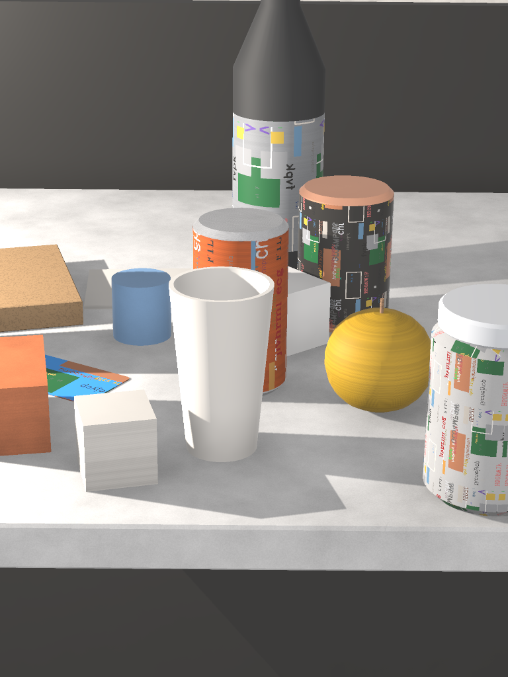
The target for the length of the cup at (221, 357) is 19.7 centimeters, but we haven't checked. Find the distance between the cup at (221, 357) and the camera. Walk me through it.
Actual size ≈ 12.5 cm
Edges: (221, 266), (221, 461)
Size in the image = 461 − 266 = 195 px
Focal length ≈ 1360 px
Distance = focal length × actual size ÷ size in the image = 1360 × 12.5 ÷ 195 = 87.2 cm
